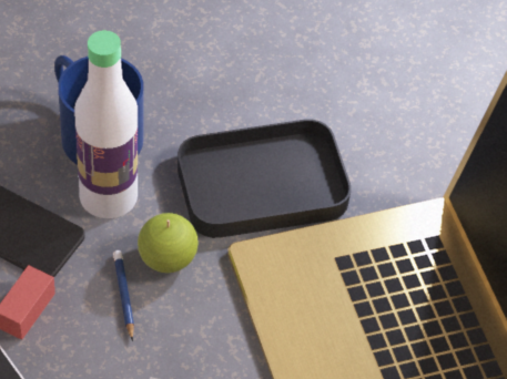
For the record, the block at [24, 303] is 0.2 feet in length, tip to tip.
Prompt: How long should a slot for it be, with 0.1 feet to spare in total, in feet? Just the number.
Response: 0.3

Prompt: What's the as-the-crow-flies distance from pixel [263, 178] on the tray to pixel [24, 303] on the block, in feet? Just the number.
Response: 0.9

